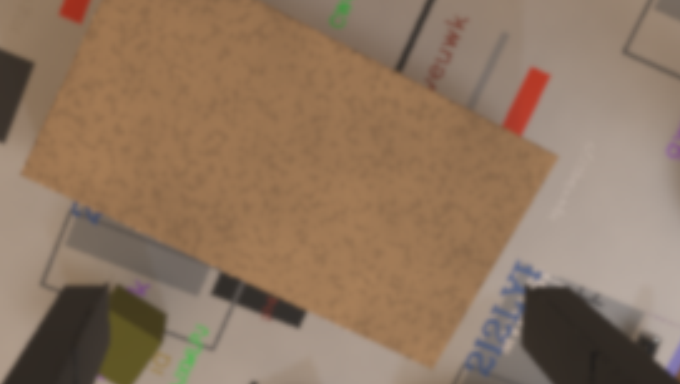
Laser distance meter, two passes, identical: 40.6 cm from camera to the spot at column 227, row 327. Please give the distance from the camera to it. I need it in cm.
40.6cm

